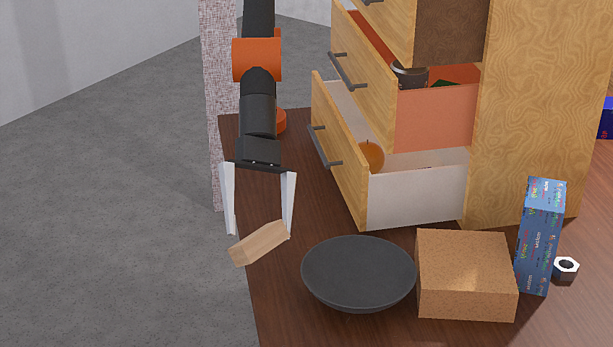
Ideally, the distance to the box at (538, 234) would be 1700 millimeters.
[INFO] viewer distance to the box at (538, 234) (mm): 1151
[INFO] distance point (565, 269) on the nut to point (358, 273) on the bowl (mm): 337
